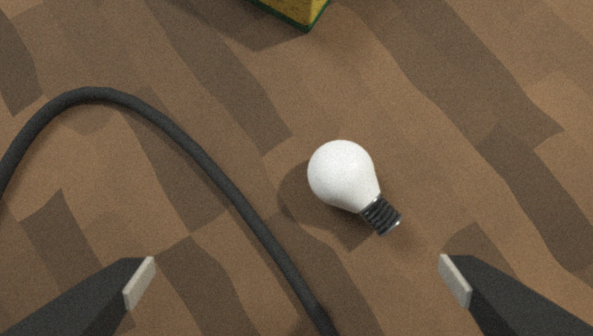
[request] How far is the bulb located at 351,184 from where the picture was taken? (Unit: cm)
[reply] 13.7 centimeters
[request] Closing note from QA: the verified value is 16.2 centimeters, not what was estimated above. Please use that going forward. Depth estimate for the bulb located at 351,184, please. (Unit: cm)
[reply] 16.2 centimeters
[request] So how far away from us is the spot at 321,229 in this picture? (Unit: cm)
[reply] 19 centimeters
